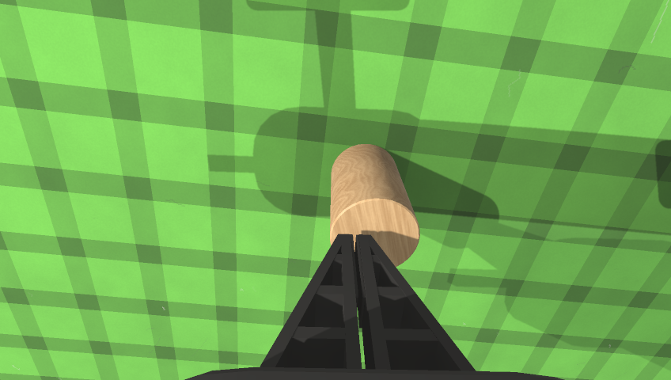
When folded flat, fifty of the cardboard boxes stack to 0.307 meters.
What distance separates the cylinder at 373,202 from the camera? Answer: ~0.124 meters.
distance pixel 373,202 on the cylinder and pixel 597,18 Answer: ~0.126 meters.
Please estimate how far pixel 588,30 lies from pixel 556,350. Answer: ~0.211 meters.
